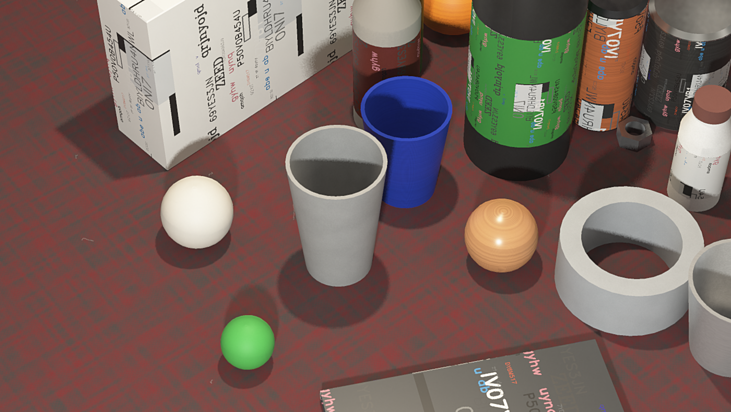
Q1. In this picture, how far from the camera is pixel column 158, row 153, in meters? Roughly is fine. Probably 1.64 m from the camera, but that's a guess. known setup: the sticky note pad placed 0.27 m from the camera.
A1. 1.31 m

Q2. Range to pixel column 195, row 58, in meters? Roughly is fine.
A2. 1.26 m

